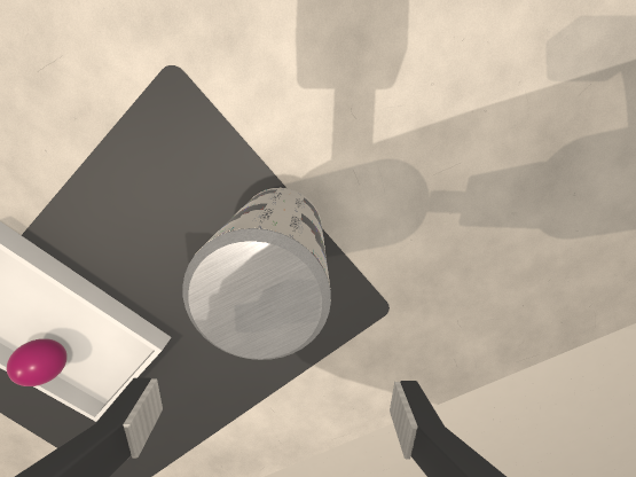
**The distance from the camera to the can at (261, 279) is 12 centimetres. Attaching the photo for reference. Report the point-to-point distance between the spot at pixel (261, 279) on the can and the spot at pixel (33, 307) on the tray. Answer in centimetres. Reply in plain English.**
The direct distance between the spot at pixel (261, 279) on the can and the spot at pixel (33, 307) on the tray works out to 26.5 centimetres.

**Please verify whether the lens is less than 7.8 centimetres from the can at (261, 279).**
No

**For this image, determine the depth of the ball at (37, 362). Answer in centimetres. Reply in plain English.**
The camera is separated from the ball at (37, 362) by 23.1 centimetres.

